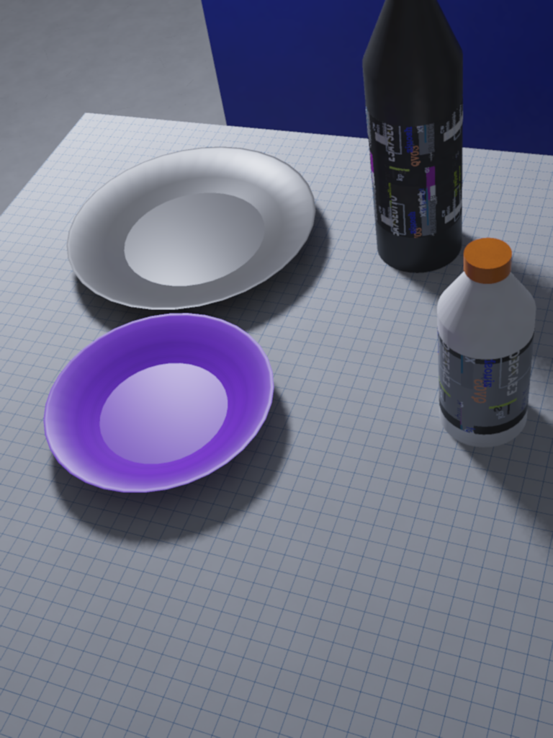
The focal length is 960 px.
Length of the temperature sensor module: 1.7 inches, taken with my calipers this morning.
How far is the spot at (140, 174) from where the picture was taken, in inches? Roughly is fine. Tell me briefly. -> 38 inches.
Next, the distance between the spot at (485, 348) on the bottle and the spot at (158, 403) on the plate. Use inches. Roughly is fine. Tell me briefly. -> 11 inches
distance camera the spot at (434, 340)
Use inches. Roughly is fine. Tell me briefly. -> Roughly 31 inches.
